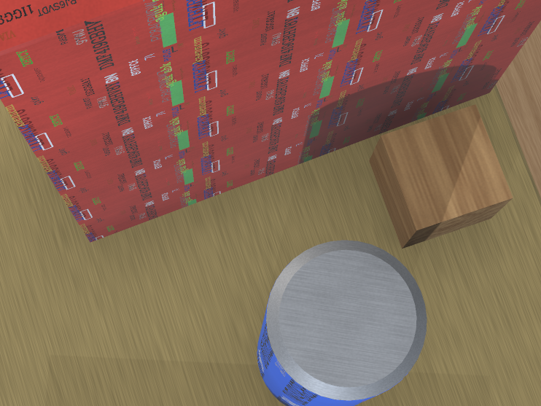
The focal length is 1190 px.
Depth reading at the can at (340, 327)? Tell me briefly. Around 38.7 centimeters.
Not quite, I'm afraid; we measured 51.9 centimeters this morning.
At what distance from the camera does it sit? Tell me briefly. 51.9 centimeters, as you mentioned.
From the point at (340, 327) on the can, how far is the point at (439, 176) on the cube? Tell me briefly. I get 17.1 centimeters.
